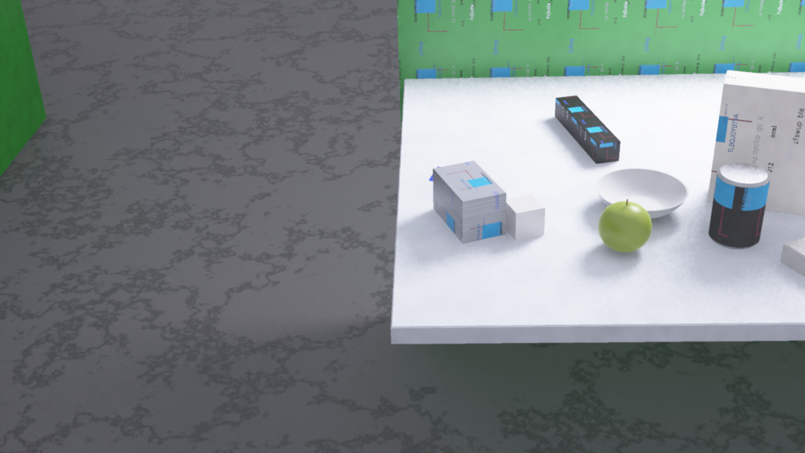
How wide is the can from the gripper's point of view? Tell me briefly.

Somewhere near 0.2 ft.

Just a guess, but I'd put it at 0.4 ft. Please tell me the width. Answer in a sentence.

I'd put it at 0.2 ft.

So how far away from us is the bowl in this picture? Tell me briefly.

About 5.4 ft from the camera.

